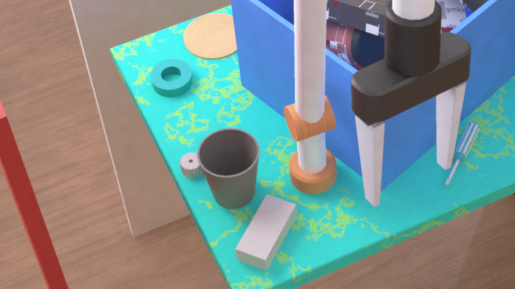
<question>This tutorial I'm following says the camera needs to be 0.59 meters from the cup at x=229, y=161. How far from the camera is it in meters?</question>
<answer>1.77 meters</answer>
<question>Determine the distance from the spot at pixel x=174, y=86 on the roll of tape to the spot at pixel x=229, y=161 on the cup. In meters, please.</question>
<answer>0.19 meters</answer>
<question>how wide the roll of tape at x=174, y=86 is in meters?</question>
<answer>0.07 meters</answer>
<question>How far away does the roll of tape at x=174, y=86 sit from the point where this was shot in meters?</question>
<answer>1.89 meters</answer>
